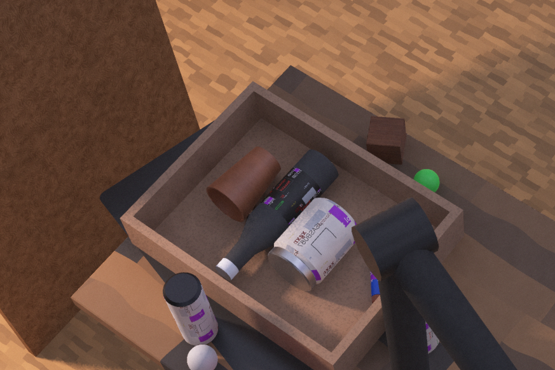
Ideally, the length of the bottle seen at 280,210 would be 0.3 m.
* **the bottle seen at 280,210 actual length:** 0.24 m
